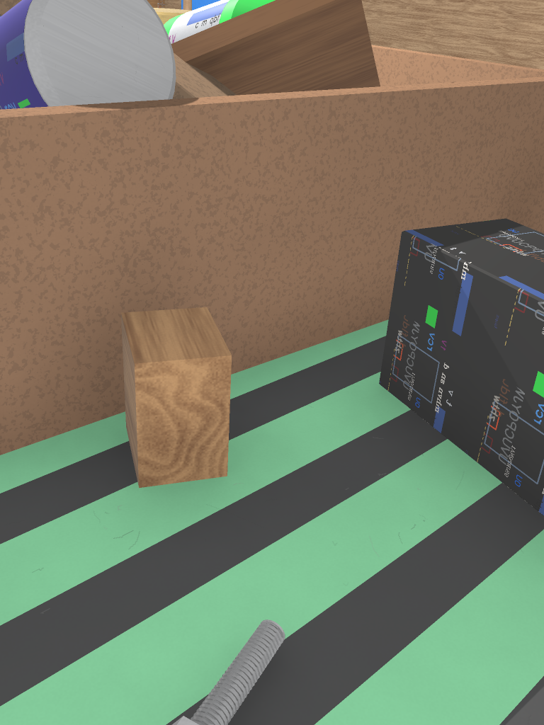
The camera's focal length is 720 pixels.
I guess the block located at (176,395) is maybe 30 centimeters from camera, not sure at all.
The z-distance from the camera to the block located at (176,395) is 24.2 centimeters.
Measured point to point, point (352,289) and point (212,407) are 14.2 centimeters apart.
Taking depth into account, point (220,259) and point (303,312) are 6.3 centimeters apart.
